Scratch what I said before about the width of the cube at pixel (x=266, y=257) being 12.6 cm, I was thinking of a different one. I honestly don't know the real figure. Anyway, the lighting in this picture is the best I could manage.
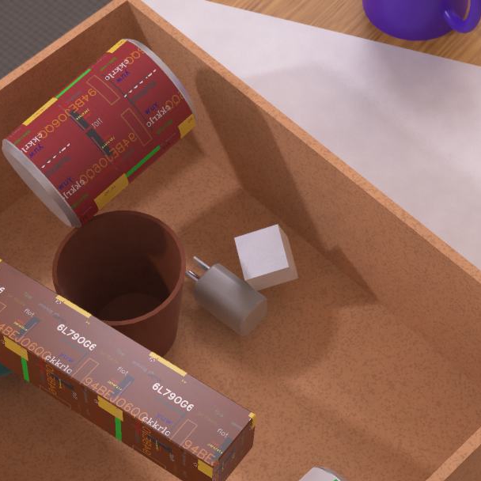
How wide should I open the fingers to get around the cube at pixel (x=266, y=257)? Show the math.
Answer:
Depth: about 81.8 cm
Edges: (241, 265), (291, 250)
Size in the image = sqrt((291 - 241)^2 + (265 - 250)^2) = 52 px
Focal length: about 1220 px
True size = depth * size in the image / focal length = 81.8 * 52 / 1220 = 3.5 cm
